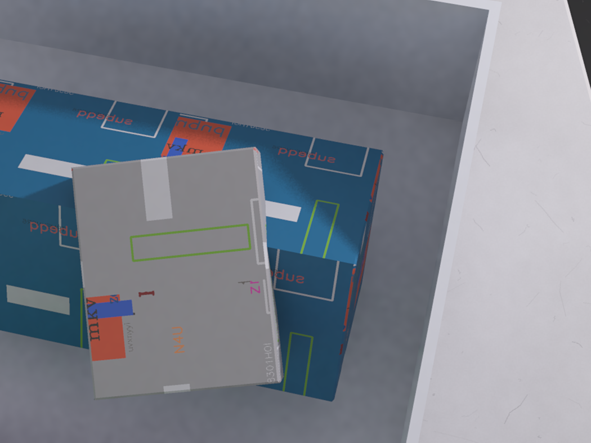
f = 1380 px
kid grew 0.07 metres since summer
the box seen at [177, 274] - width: 0.07 metres
